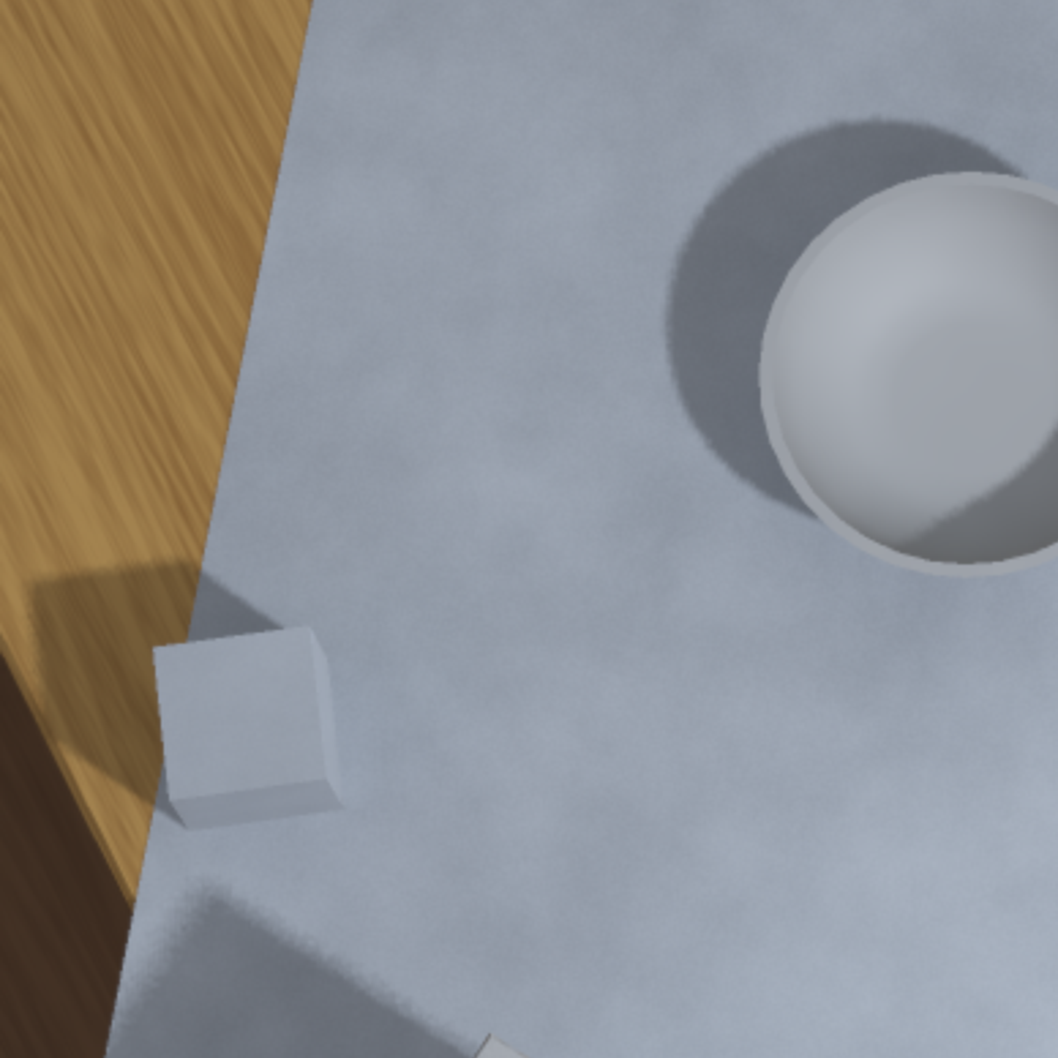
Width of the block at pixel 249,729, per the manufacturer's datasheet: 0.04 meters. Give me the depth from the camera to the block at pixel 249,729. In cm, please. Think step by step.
Real span ≈ 4.0 cm (given)
Edges: (164, 740), (331, 717)
Apparent span = √((331 - 164)² + (740 - 717)²) = 169 px
Focal length ≈ 7710 px
Distance = focal length × real span / apparent span = 7710 × 4.0 / 169 = 182.5 cm
